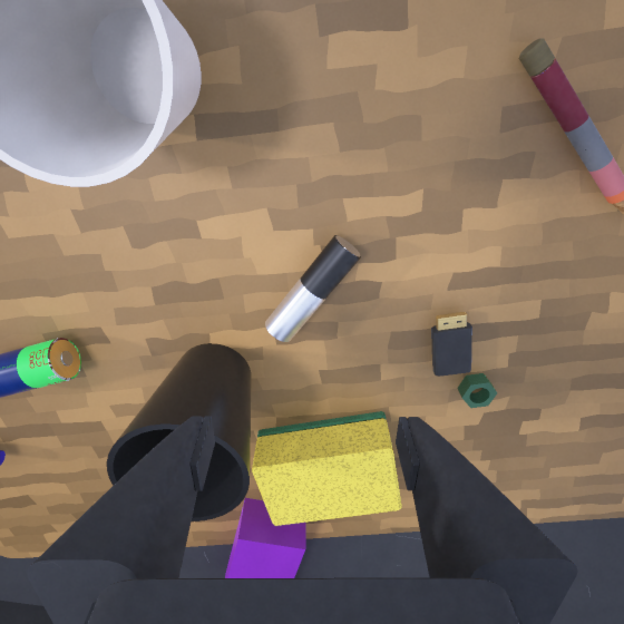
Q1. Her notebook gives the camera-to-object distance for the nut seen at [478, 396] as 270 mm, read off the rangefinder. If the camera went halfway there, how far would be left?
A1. 135 mm.

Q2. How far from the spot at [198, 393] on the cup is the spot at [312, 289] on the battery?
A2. Roughly 79 mm.

